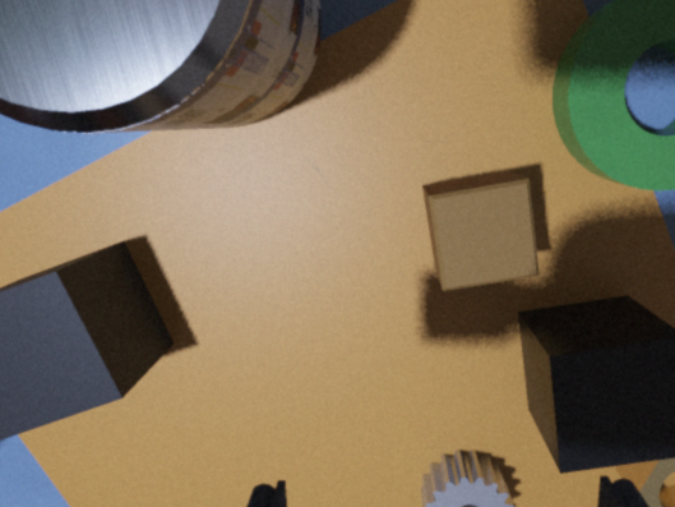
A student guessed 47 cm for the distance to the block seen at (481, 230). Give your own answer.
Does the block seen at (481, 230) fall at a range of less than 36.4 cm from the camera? yes
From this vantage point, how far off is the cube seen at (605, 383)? 18 cm
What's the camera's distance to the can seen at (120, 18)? 10.4 cm
